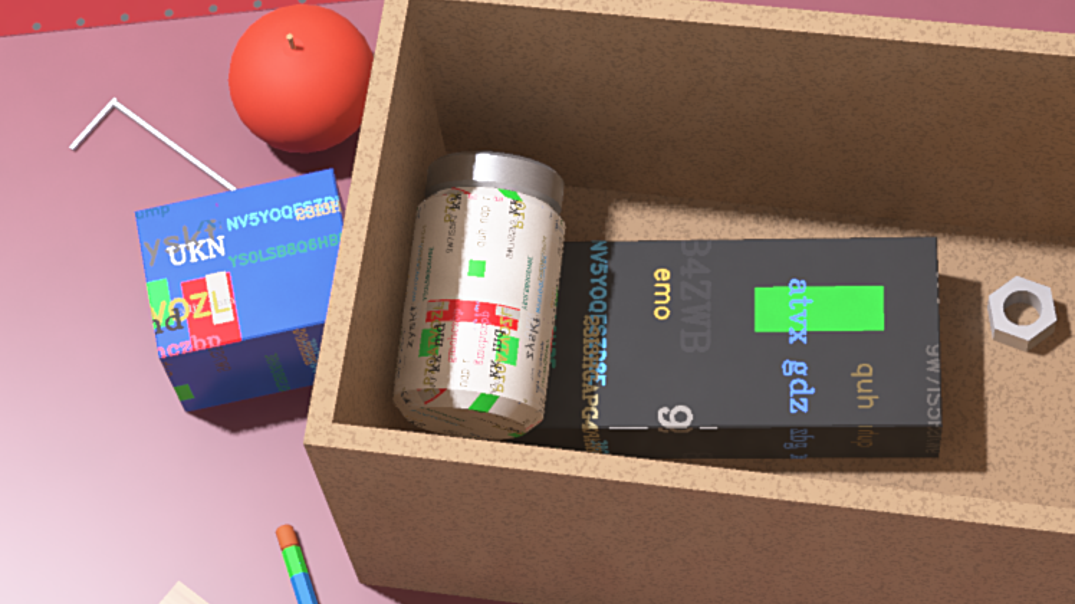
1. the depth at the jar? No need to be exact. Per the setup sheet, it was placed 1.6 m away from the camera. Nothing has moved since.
1.6 m.
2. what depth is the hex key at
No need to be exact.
1.8 m.
